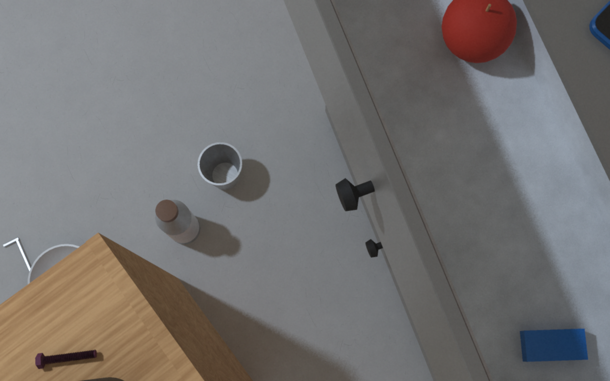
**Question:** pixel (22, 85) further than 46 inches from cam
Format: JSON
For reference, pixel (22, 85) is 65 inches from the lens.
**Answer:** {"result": true}

